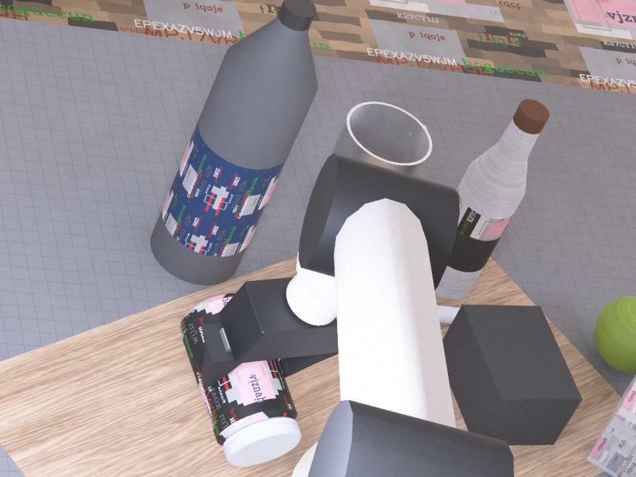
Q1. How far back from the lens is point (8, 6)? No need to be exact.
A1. Approx. 3.2 meters.

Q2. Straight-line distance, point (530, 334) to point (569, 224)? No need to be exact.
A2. Approx. 0.3 meters.

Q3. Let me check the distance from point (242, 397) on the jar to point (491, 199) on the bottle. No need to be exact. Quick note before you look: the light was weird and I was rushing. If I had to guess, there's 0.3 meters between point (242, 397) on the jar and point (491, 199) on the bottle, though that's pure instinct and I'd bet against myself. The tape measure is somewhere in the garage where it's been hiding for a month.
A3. Approx. 0.4 meters.

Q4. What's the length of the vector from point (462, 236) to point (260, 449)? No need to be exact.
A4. Approx. 0.4 meters.

